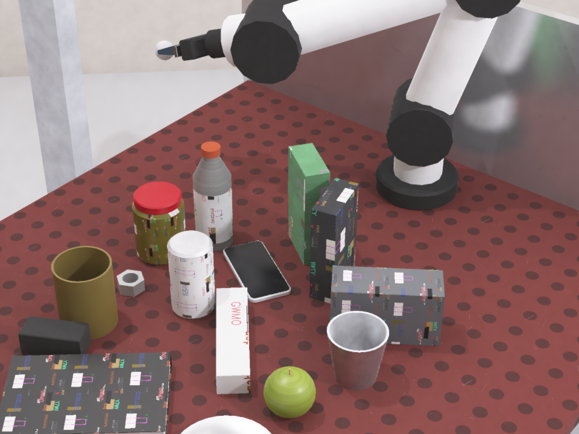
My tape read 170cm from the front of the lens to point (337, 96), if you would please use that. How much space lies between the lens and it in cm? 170
